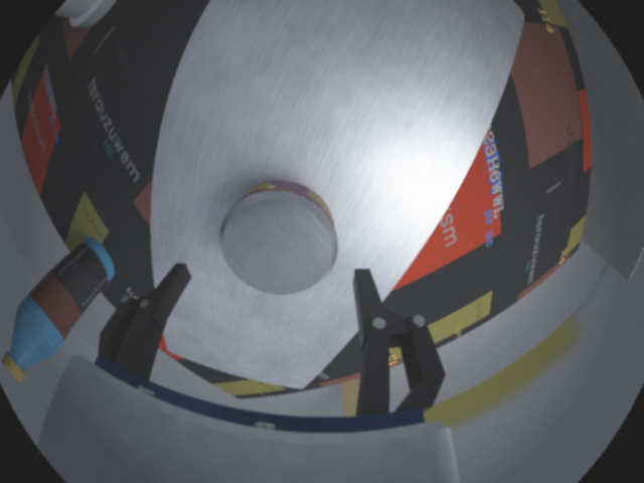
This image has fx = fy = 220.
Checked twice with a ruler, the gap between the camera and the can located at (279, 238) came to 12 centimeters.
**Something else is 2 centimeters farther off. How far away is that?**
14 centimeters.

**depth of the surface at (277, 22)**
8.1 centimeters.

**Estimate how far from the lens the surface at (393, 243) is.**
16 centimeters.

